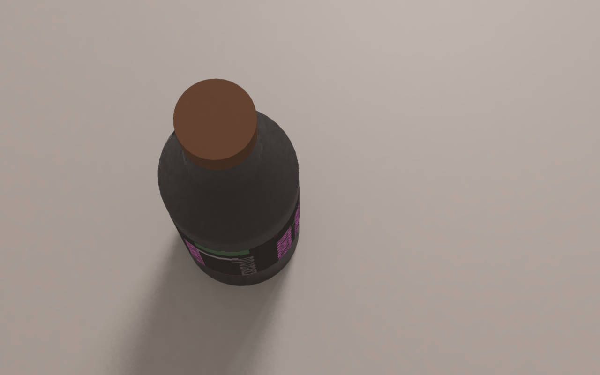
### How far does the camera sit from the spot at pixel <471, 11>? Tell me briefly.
Around 740 millimeters.

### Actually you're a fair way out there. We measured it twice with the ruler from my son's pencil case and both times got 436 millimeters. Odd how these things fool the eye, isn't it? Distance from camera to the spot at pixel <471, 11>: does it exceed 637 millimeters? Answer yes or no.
No

